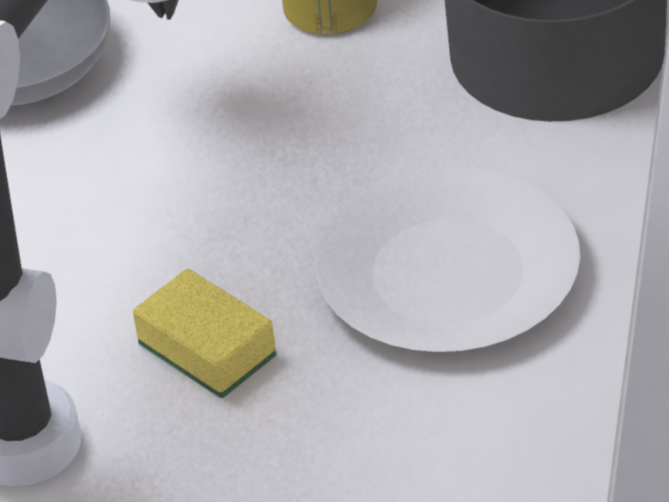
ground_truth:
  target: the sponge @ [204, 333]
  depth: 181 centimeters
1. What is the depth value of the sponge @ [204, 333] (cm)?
It's 181 centimeters, as stated.
